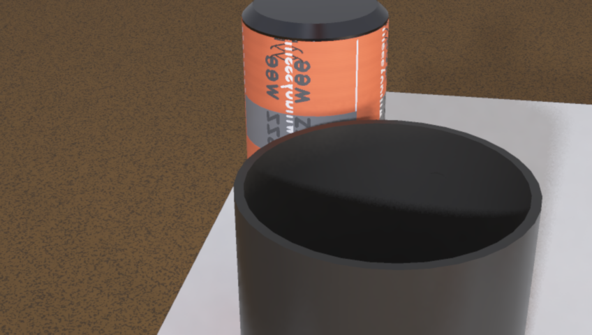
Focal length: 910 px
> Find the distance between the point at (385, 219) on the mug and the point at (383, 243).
Just about 0.4 inches.
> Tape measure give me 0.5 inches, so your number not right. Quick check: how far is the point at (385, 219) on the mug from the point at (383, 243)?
I get 0.5 inches.
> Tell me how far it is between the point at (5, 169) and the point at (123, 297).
I get 16.6 inches.
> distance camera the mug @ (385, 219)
15.8 inches.
